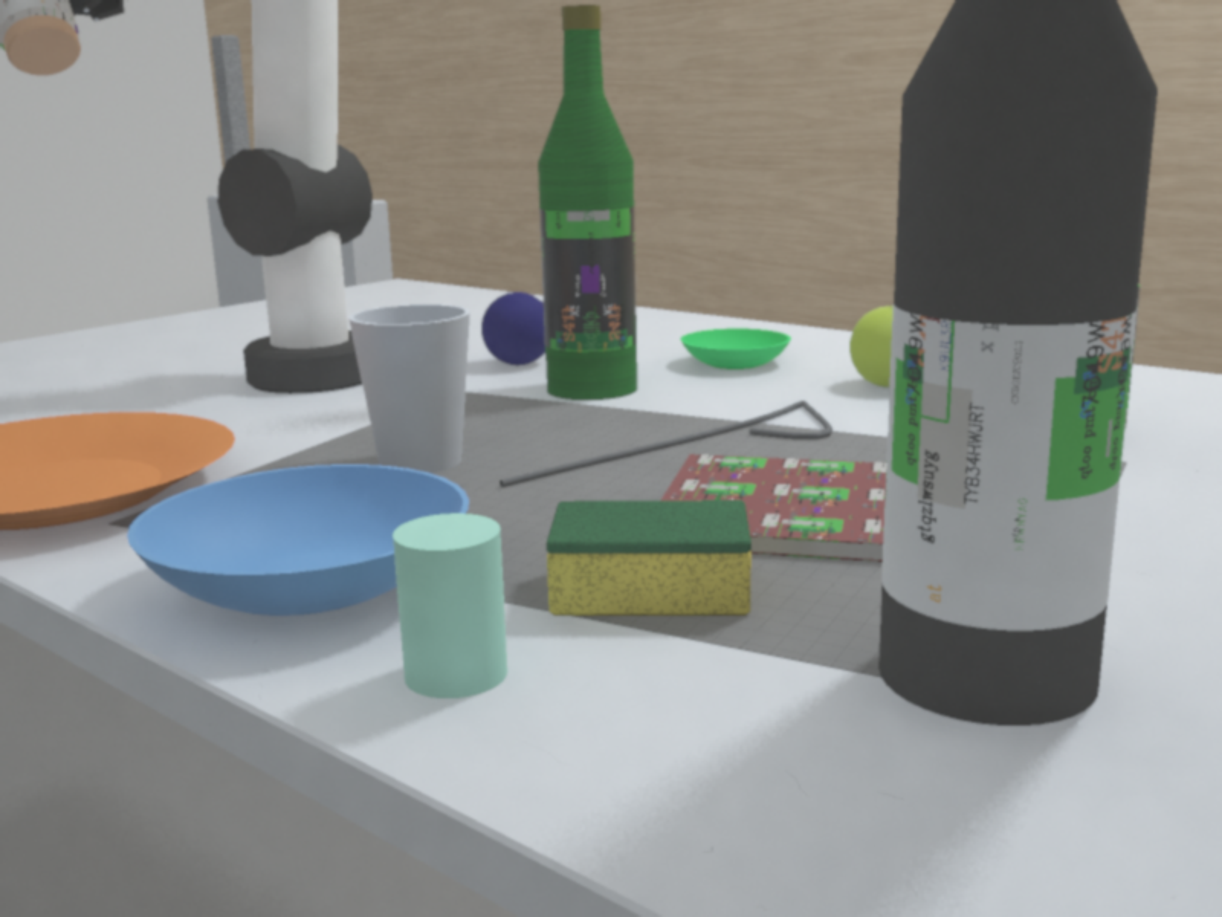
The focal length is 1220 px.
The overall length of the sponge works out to 94 mm.
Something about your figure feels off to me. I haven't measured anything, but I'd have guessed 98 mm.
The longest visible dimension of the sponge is 94 mm.
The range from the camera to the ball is 1082 mm.
